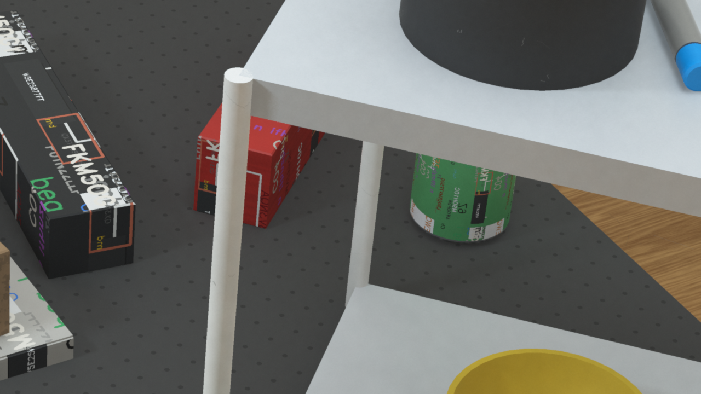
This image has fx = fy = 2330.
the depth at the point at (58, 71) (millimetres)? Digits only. 1319
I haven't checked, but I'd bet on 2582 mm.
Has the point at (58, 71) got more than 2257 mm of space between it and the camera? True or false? false
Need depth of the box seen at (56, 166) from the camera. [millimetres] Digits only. 1175
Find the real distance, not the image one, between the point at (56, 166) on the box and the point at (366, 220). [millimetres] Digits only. 165
